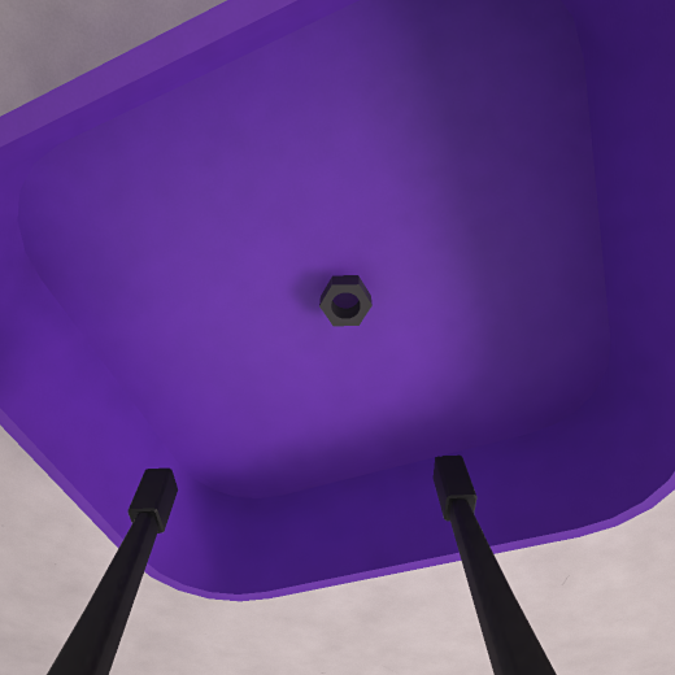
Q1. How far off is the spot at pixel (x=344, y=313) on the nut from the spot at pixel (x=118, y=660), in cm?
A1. 37.4 centimetres.

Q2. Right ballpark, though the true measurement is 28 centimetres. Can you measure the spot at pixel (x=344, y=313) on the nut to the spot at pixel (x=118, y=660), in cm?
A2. 28 centimetres.

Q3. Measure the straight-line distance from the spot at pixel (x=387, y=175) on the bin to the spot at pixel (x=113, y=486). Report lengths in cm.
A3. 13.3 centimetres.

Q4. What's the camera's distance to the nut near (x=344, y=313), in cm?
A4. 15.1 centimetres.

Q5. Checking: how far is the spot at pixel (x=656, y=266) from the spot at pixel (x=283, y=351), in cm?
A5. 11.1 centimetres.

